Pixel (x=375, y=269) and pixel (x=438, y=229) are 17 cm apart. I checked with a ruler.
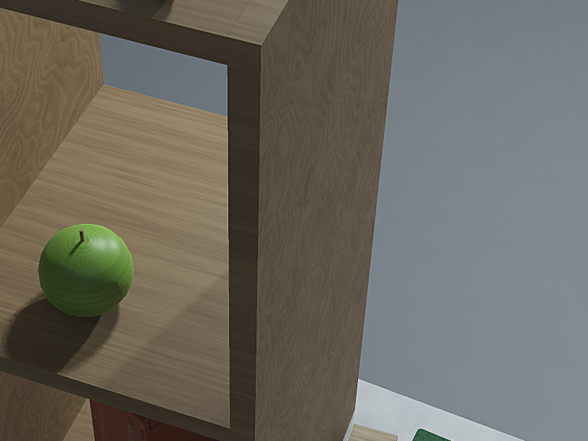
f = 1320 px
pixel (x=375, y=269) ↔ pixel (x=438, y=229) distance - 17 cm
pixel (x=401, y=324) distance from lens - 243.8 cm
